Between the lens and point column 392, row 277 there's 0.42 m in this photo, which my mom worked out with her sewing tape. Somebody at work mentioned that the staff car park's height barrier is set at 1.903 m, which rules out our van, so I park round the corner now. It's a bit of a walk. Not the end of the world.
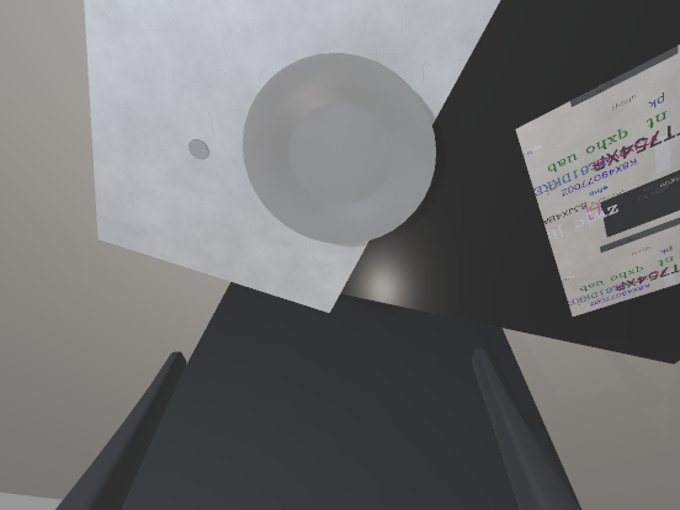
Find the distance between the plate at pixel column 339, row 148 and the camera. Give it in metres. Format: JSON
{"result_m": 0.321}

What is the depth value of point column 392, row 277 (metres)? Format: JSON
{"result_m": 0.42}

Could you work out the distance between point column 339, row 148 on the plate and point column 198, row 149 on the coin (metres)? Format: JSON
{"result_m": 0.145}

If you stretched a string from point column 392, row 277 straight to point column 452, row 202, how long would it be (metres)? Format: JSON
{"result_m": 0.126}

